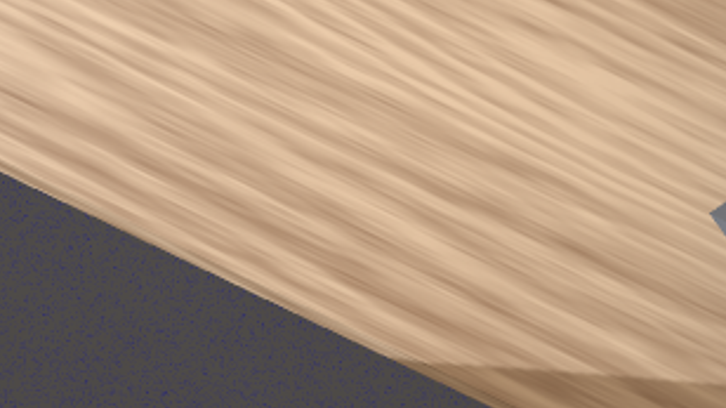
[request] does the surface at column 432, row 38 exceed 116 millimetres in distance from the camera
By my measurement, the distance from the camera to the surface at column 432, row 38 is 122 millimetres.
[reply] Yes
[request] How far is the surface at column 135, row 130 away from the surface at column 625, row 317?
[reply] 52 millimetres
